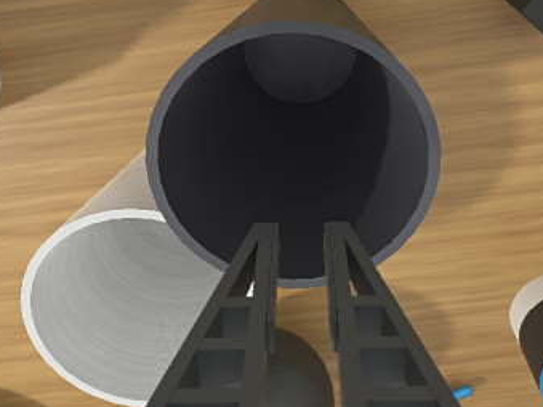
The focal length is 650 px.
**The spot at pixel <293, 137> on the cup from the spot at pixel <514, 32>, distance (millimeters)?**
roughly 100mm

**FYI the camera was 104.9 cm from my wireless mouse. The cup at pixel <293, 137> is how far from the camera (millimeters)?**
Estimated at 242mm.

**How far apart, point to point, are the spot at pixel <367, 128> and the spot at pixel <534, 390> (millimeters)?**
Roughly 198mm.

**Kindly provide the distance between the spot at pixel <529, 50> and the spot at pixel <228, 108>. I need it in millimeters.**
Close to 127mm.

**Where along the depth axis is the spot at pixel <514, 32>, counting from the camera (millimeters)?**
I'd estimate 250mm.

